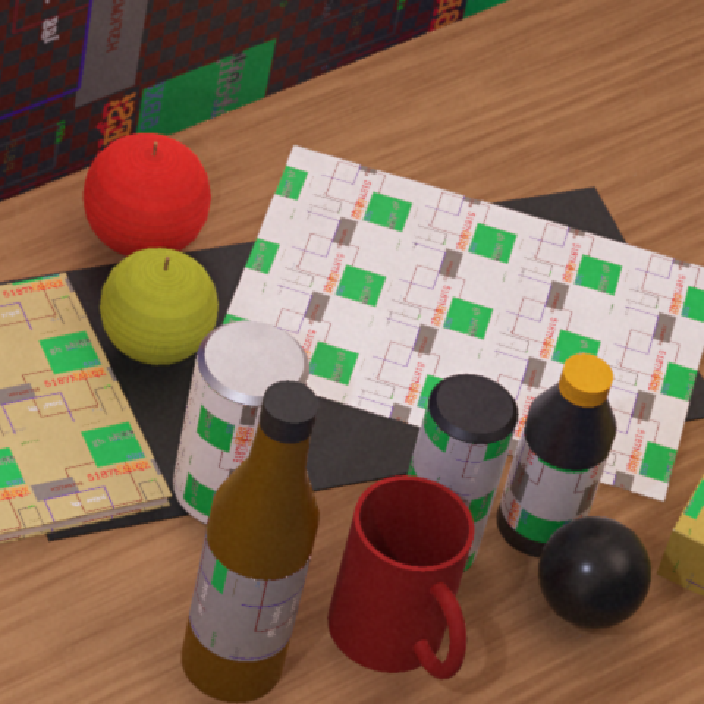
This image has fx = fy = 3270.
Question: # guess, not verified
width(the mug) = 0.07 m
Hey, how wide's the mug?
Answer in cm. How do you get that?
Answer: Depth ≈ 187.5 cm
Opposite edges: (338, 567), (459, 580)
Span in pixels = √((459 - 338)² + (580 - 567)²) = 122 px
Physical span = depth × span in pixels / focal length = 187.5 × 122 / 3270 = 7.0 cm
